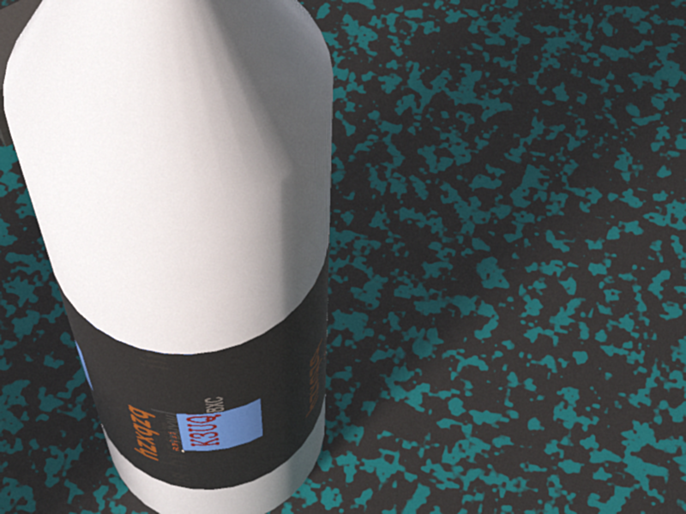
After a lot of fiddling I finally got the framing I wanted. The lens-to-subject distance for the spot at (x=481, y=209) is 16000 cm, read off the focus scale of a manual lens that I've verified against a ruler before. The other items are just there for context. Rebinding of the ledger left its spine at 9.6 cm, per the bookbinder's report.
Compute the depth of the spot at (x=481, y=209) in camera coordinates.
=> About 64.9 cm, going by the photo. Is 16000 cm a typo?
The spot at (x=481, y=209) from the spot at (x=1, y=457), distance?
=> Approximately 23 cm
